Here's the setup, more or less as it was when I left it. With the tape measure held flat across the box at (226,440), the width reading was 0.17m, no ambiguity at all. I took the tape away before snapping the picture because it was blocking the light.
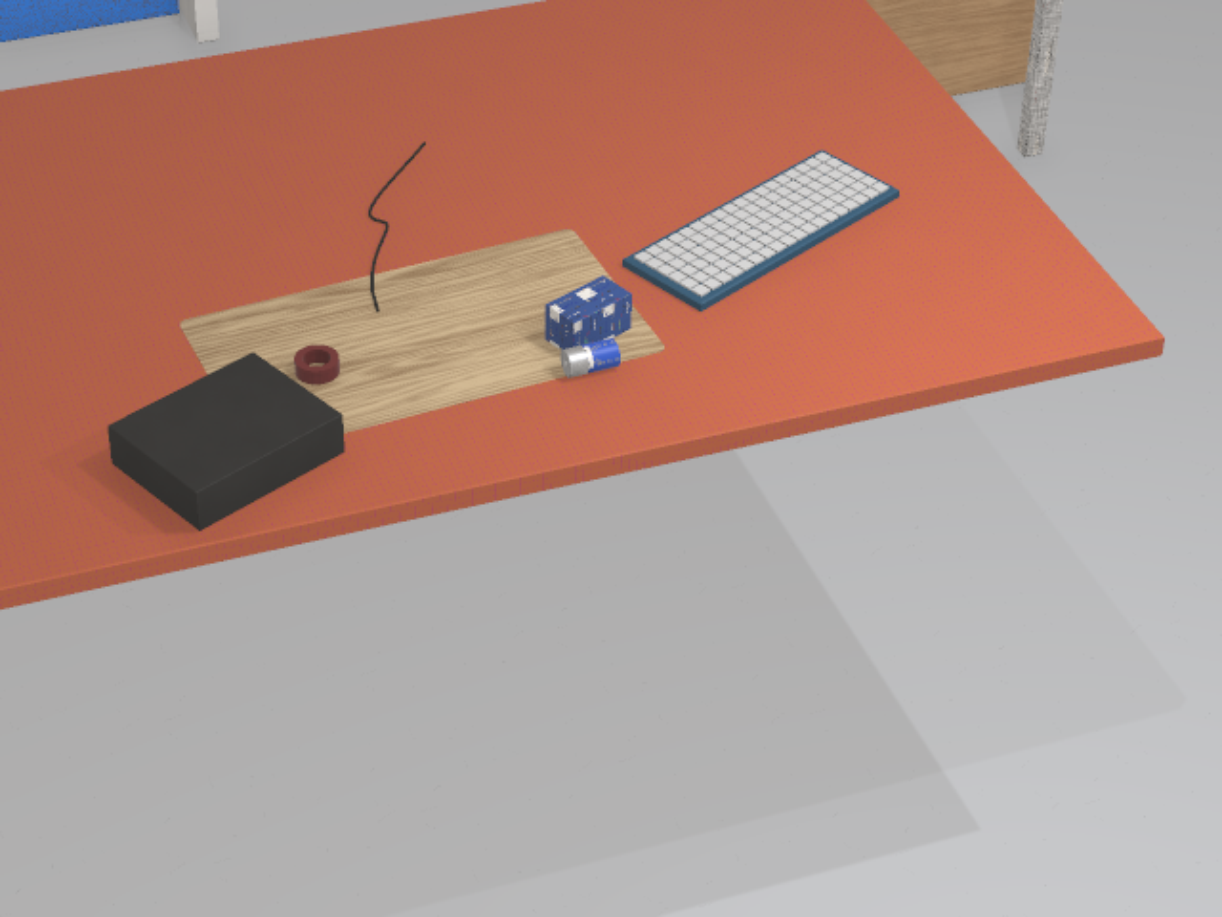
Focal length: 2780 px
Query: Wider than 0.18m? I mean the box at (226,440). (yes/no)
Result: no
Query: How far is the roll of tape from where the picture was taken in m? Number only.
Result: 2.59
